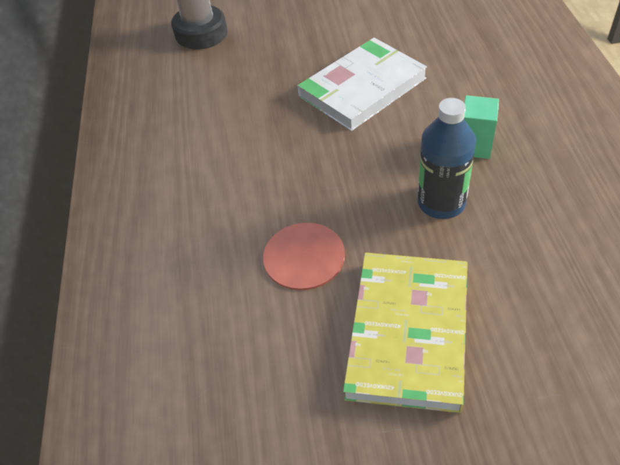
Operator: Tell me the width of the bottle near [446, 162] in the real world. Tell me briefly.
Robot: For the bottle near [446, 162], the width is 62 mm.
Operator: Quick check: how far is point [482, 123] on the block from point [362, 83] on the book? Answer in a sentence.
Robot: The Euclidean distance from point [482, 123] on the block to point [362, 83] on the book measures 221 mm.
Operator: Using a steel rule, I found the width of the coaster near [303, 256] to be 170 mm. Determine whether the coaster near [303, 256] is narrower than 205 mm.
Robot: Yes.
